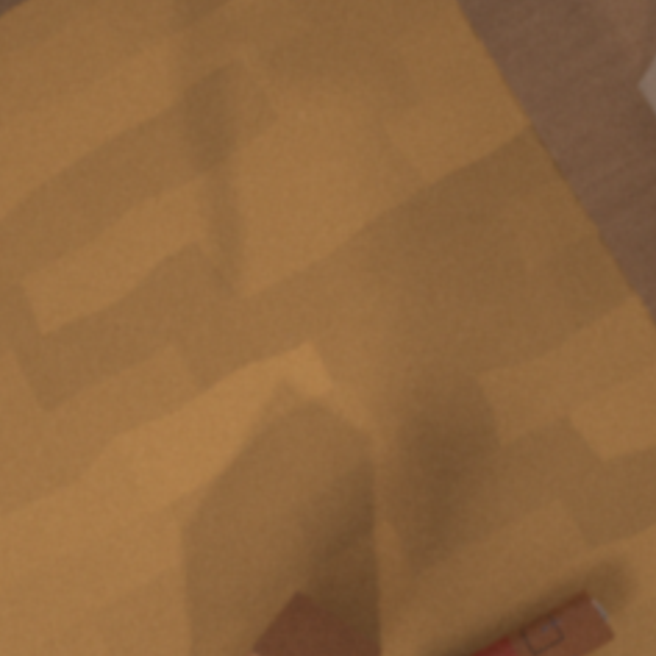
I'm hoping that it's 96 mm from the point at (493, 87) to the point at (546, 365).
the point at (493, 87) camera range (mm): 309
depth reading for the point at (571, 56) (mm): 1019
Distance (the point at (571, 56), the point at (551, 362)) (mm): 820
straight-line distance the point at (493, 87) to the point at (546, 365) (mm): 99
